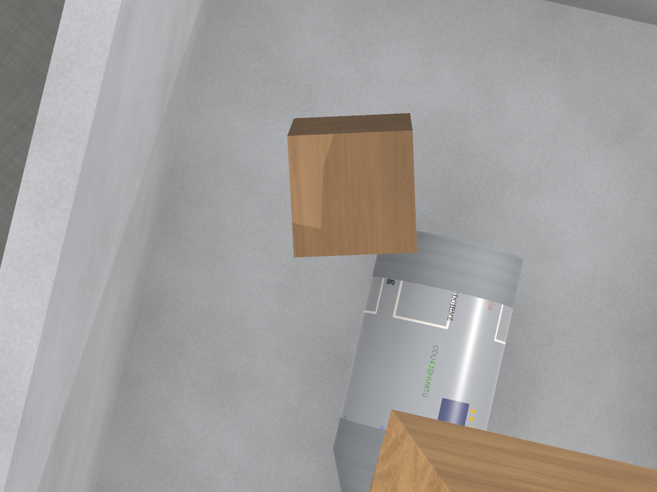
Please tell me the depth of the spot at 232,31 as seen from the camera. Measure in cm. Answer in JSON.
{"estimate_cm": 49.3}
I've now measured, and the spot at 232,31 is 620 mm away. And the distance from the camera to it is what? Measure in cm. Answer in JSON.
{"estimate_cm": 62}
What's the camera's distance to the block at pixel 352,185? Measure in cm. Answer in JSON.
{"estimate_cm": 52.8}
